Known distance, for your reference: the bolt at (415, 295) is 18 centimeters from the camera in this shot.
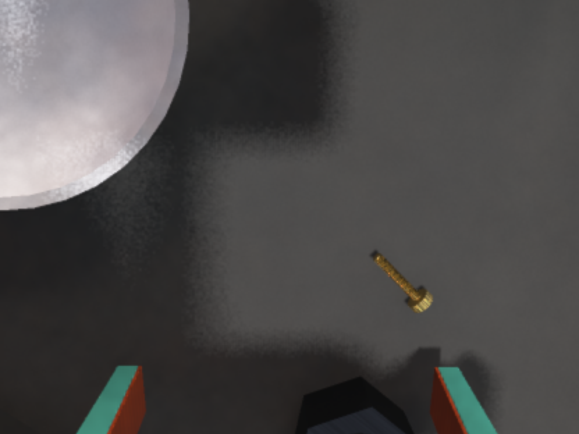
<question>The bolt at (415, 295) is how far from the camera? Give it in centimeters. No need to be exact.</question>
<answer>18 centimeters</answer>
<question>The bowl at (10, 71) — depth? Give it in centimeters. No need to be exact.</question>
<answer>around 16 centimeters</answer>
